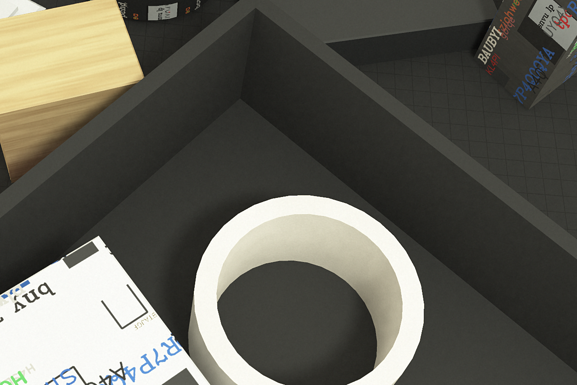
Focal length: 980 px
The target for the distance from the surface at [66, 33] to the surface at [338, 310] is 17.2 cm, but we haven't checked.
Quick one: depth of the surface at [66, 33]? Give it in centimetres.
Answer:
I'd say 42.9 cm.
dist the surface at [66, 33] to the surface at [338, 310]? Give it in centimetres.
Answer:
Close to 17.3 cm.
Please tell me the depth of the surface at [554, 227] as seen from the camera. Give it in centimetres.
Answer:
I'd say 39.9 cm.
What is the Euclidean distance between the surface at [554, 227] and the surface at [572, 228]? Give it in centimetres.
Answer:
roughly 9.6 cm
